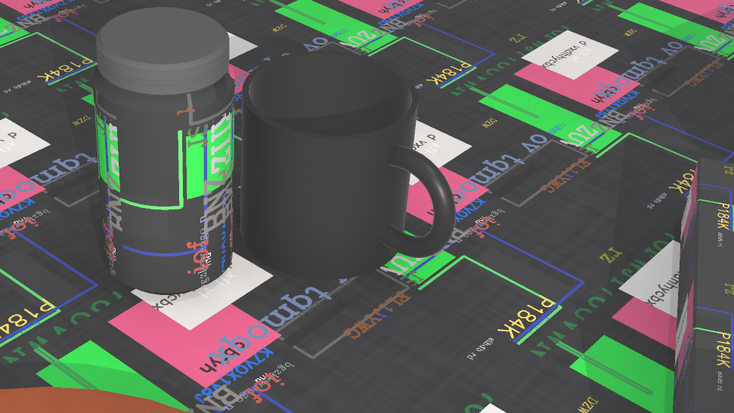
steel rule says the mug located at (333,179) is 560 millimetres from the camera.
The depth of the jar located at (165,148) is 522 millimetres.
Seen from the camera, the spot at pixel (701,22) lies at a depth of 851 millimetres.
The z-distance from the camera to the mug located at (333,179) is 560 millimetres.
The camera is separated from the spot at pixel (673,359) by 563 millimetres.
